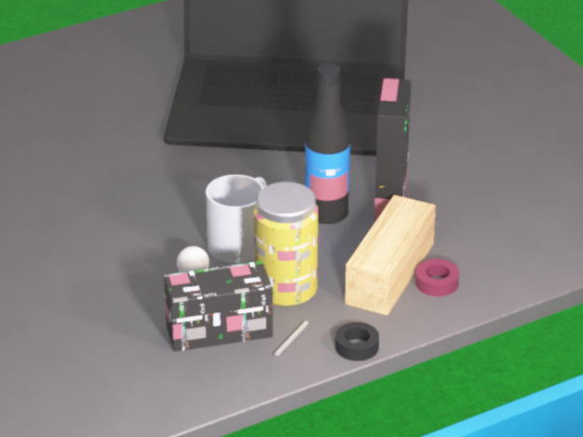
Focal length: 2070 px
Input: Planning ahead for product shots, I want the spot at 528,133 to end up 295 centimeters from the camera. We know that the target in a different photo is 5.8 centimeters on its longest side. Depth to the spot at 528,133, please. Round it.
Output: 303 centimeters
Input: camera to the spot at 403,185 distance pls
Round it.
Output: 280 centimeters
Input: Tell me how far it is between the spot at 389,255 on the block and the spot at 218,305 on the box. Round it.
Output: 24 centimeters
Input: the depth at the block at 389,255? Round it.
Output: 268 centimeters
